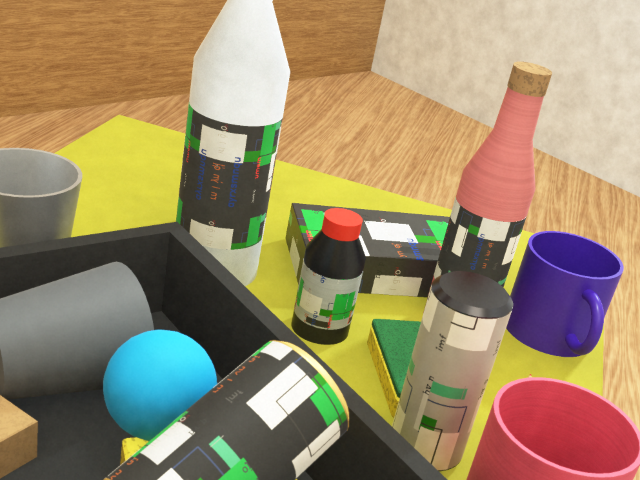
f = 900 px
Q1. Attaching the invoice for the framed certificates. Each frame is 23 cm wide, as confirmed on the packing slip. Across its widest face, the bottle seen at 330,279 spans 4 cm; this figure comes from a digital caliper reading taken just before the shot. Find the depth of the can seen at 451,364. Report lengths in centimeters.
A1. 48.3 cm.

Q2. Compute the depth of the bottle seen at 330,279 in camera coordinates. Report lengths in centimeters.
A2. 59.2 cm.

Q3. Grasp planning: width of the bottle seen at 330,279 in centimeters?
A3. 4 cm.

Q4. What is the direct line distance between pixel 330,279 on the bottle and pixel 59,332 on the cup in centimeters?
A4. 18.7 cm.

